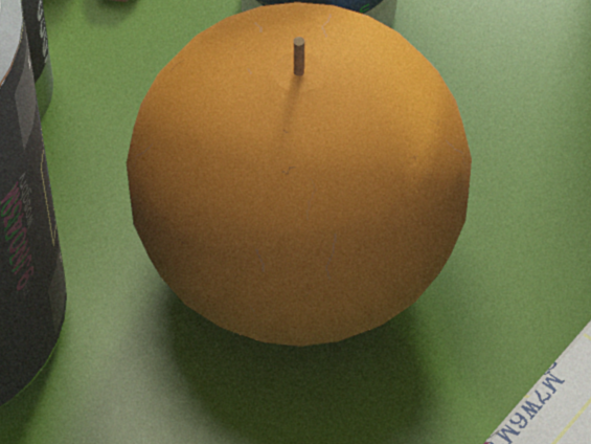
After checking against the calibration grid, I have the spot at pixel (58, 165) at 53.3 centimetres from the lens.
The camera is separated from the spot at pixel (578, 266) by 51.5 centimetres.
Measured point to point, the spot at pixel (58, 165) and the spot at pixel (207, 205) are 9.2 centimetres apart.
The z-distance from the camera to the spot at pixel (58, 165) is 53.3 centimetres.
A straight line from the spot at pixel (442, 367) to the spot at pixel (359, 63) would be 8.2 centimetres long.
